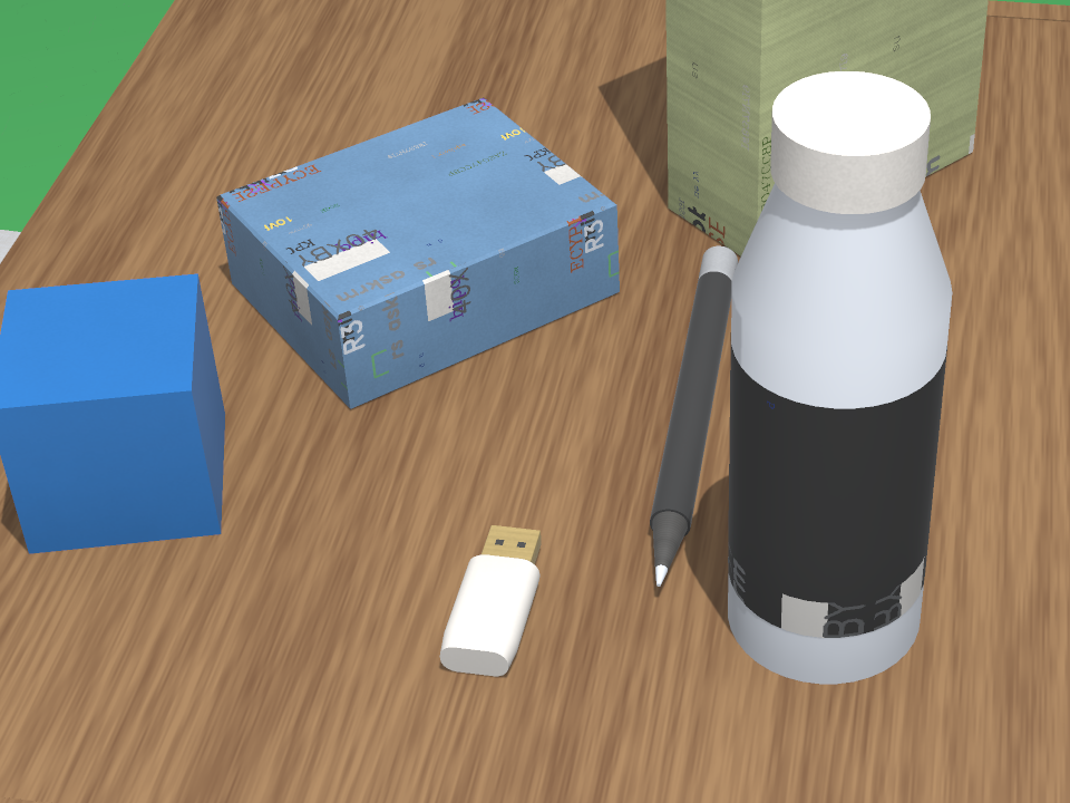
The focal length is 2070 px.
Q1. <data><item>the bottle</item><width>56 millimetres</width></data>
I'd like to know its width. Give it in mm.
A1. 56 millimetres.

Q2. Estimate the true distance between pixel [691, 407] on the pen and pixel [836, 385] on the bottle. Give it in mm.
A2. Approx. 152 millimetres.

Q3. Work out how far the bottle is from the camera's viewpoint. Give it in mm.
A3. Approx. 526 millimetres.

